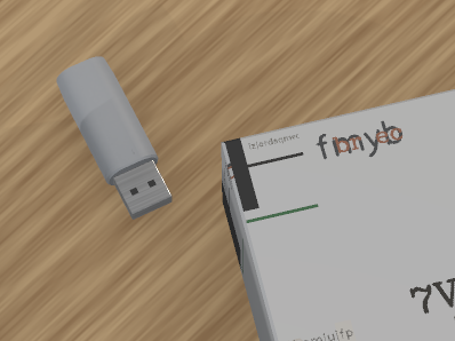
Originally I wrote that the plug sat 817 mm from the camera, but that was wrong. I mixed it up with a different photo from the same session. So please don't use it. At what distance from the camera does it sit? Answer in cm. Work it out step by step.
True size: about 4.7 cm
Edge pixels: (77, 64), (153, 210)
Apparent size = sqrt((153 - 77)^2 + (210 - 64)^2) = 165 px
Focal length: about 2630 px
Distance = focal length * true size / apparent size = 2630 * 4.7 / 165 = 74.9 cm
